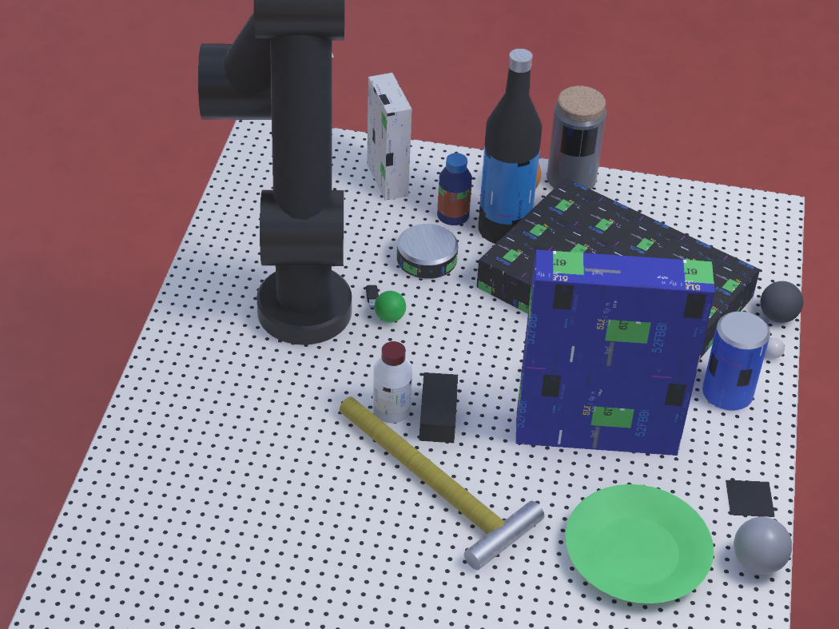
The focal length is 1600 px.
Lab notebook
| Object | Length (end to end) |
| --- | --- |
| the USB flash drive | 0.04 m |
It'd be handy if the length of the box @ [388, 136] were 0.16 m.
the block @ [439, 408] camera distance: 2.01 m
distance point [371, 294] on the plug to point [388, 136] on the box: 0.24 m
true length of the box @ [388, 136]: 0.18 m
